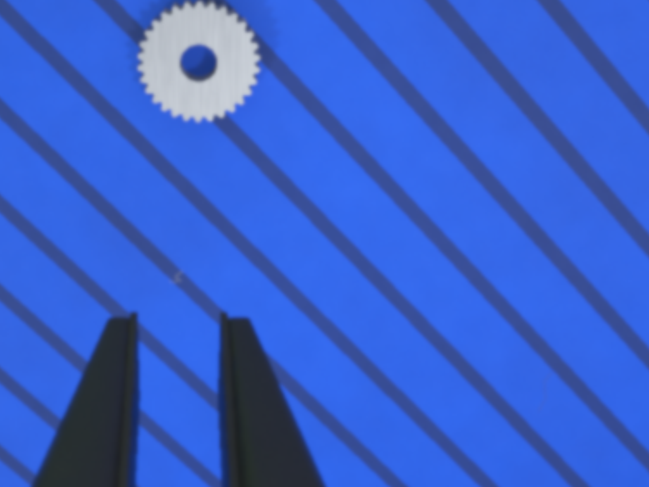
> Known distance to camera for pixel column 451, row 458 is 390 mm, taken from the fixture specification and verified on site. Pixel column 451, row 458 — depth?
390 mm
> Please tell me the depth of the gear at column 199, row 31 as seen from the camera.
301 mm
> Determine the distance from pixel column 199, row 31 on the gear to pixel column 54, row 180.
76 mm
